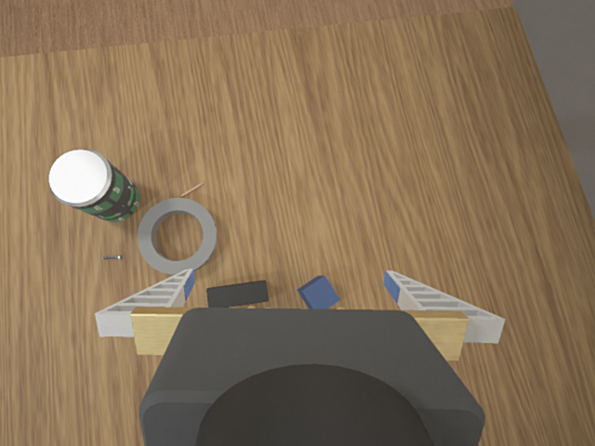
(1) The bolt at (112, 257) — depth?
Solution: 40.4 cm
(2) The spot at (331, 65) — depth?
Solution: 54.1 cm
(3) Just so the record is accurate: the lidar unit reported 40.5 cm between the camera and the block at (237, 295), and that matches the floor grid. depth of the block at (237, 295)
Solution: 40.5 cm
